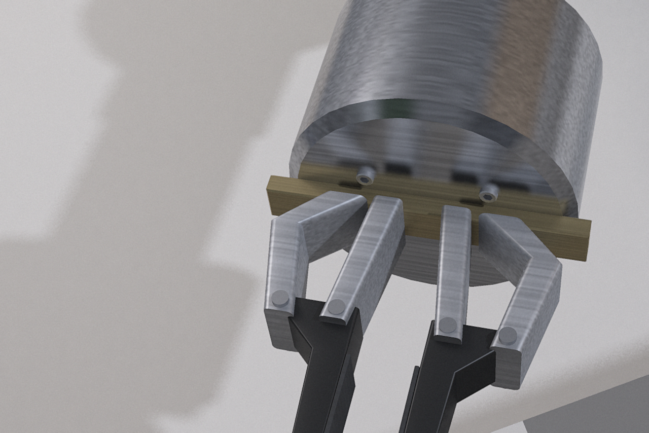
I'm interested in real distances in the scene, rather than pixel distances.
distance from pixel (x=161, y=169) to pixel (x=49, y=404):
12.8cm.
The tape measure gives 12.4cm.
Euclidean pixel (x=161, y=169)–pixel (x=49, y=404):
12.4cm.
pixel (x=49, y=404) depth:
52.6cm.
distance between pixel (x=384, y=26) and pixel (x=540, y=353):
19cm.
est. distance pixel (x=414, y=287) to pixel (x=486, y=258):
17.5cm.
